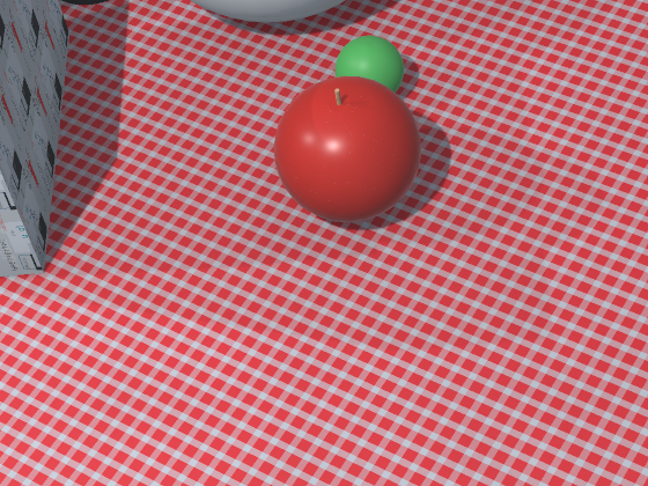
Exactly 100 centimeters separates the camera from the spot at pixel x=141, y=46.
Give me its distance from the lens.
100 centimeters
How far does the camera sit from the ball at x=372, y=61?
~91.9 centimeters
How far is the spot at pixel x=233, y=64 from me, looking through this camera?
~98.1 centimeters
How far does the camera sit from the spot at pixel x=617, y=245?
~86.7 centimeters
